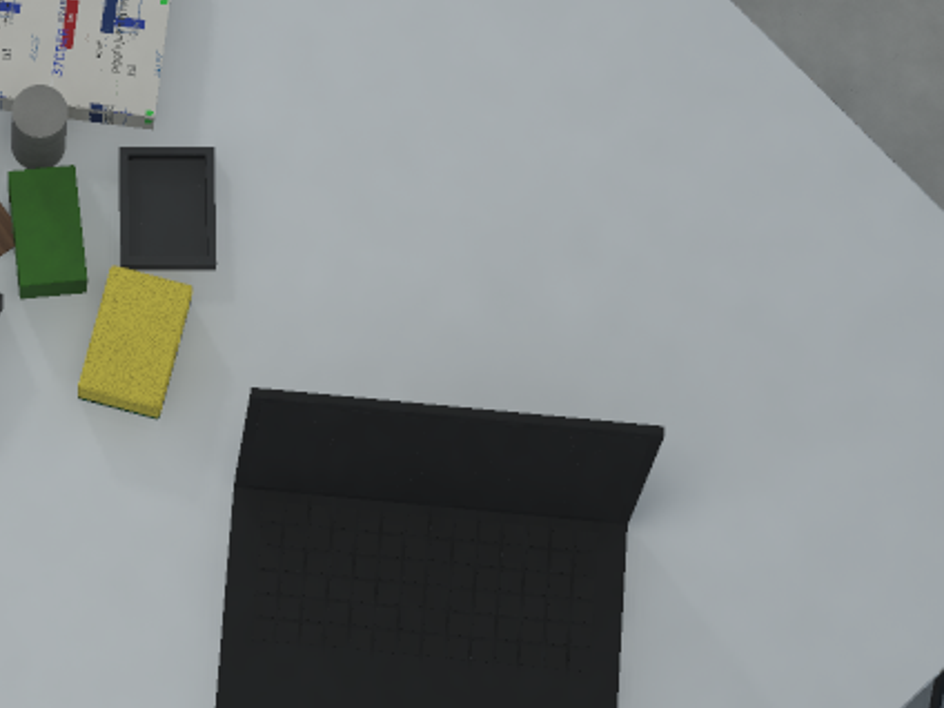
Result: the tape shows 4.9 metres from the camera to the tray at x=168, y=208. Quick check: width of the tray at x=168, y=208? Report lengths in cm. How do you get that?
Depth = 490.0 cm, as given
Endpoints: (121, 208), (214, 208)
Size in pixels = 214 − 121 = 93 px
Focal length ≈ 4450 px
True size = depth × size in pixels ÷ focal length = 490.0 × 93 ÷ 4450 = 10.2 cm
